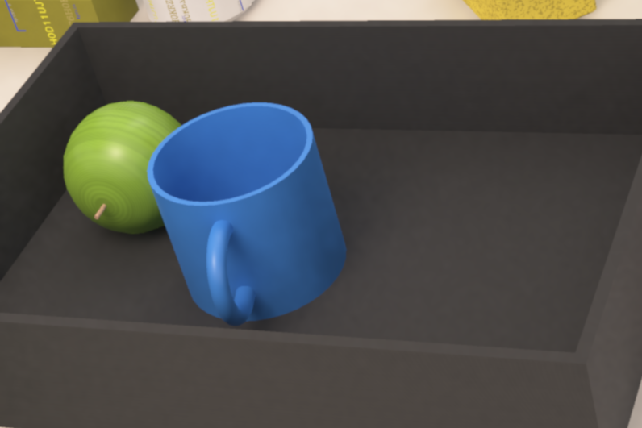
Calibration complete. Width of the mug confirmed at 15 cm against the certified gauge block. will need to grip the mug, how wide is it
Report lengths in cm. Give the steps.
Actual span ~ 15.0 cm (as stated)
There's nothing to calculate: the width is 15.0 cm.
